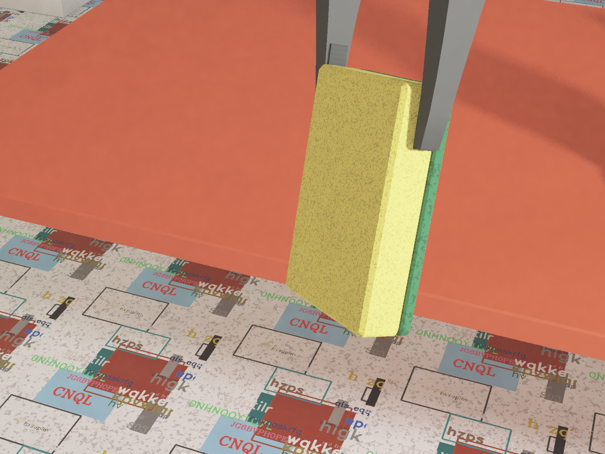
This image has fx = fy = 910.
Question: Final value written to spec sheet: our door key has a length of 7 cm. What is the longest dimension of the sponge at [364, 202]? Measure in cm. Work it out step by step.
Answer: Depth ≈ 40.2 cm
Endpoints: (341, 323), (388, 75)
Size in the image = √((388 − 341)² + (323 − 75)²) = 252 px
Real size = depth × size in the image ÷ focal length = 40.2 × 252 ÷ 910 = 11.1 cm
